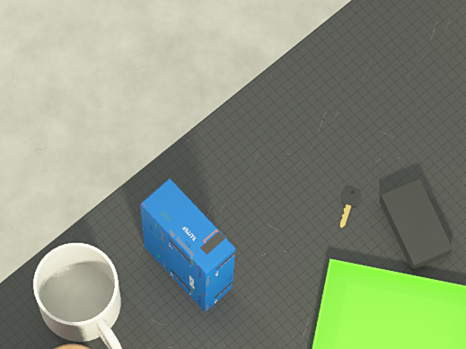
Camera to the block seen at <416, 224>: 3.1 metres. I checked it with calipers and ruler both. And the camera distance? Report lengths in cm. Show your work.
Distance from the camera ≈ 310.0 cm, as given
Answer: 310.0 cm
